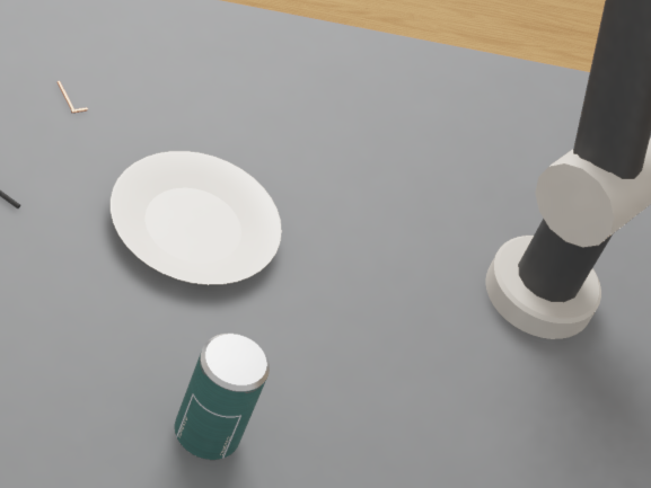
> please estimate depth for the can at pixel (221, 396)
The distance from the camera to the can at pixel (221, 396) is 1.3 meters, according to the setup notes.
No need to estimate: it's 1.3 meters.
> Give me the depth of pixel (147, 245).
It's 1.47 meters away.
